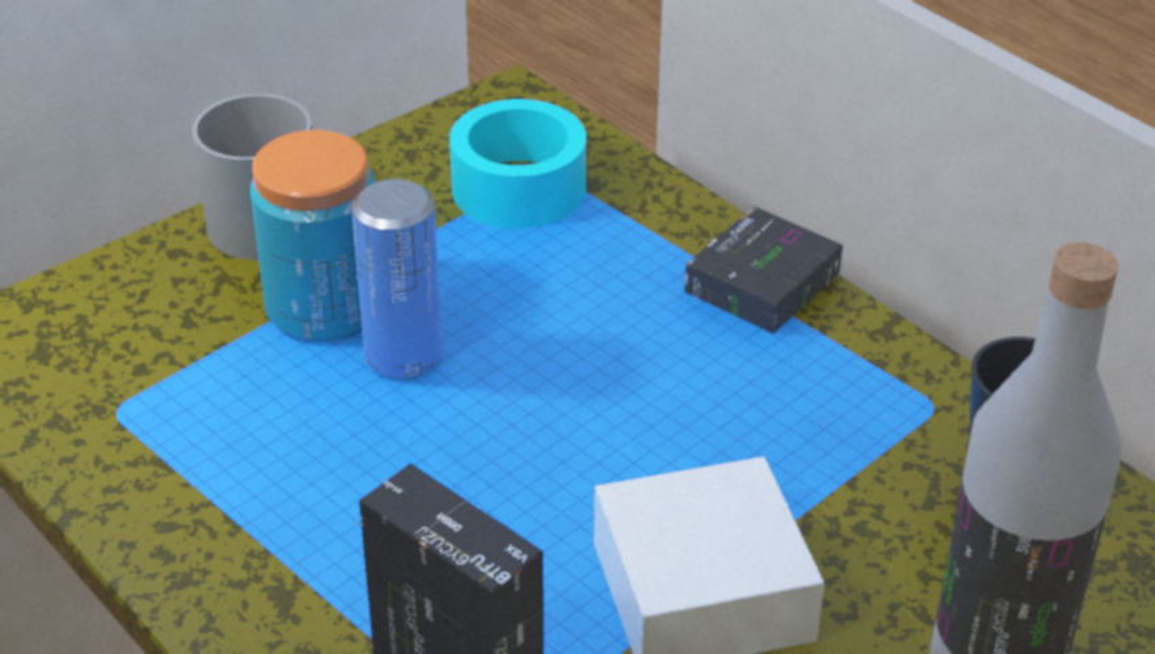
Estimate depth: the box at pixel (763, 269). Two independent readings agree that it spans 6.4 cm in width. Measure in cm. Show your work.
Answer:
Physical size = 6.4 cm (given)
Edges: (712, 244), (816, 293)
Size in pixels = √((816 − 712)² + (293 − 244)²) = 115 px
Focal length ≈ 1910 px
Depth = focal length × physical size ÷ size in pixels = 1910 × 6.4 ÷ 115 = 106.3 cm
